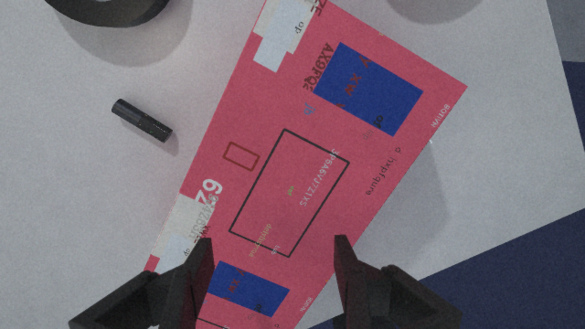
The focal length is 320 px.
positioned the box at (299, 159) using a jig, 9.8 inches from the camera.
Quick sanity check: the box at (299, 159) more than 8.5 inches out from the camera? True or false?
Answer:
true
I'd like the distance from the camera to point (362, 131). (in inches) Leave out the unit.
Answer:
9.5
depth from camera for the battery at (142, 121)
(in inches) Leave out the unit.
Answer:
13.5
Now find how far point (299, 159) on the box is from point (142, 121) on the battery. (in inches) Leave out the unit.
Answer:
7.7
